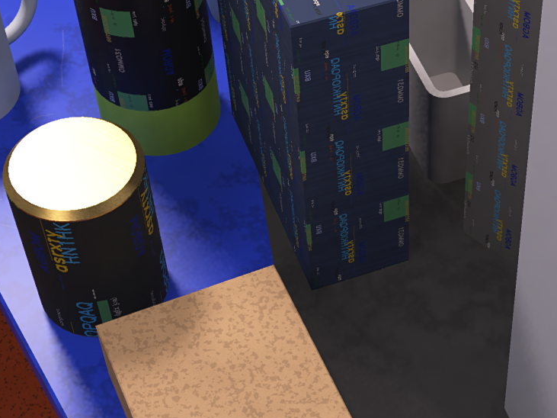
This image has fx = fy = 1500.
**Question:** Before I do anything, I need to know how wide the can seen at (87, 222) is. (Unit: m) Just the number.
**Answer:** 0.072

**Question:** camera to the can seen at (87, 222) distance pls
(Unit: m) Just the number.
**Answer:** 0.775

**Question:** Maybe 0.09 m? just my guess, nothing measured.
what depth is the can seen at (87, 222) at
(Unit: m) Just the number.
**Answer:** 0.775

